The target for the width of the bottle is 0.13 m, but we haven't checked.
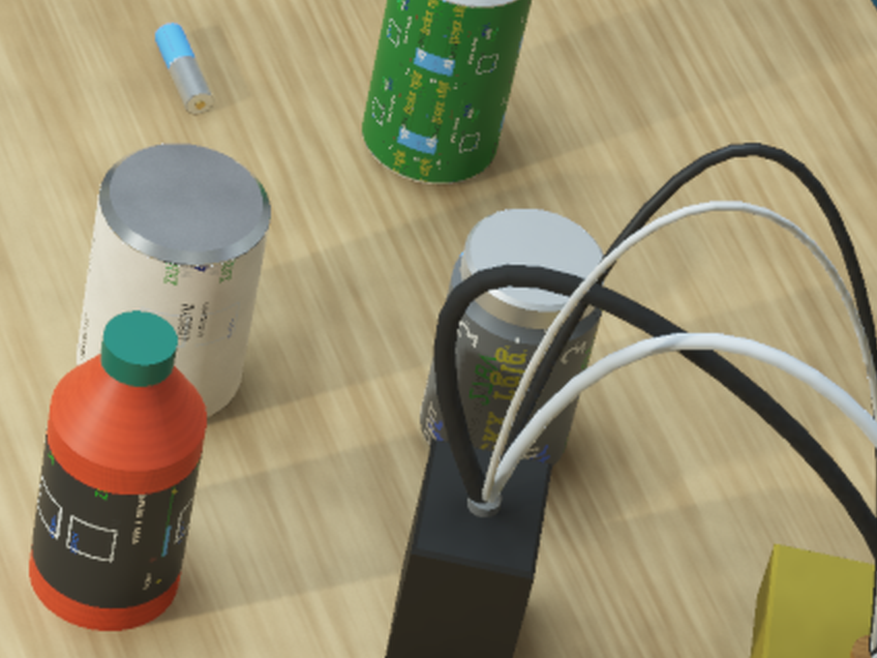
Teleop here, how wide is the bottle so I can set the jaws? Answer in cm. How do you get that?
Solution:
Depth ≈ 164.7 cm
Edge pixels: (44, 460), (196, 481)
Size in the image = √((196 − 44)² + (481 − 460)²) = 153 px
Focal length ≈ 4030 px
True size = depth × size in the image ÷ focal length = 164.7 × 153 ÷ 4030 = 6.3 cm
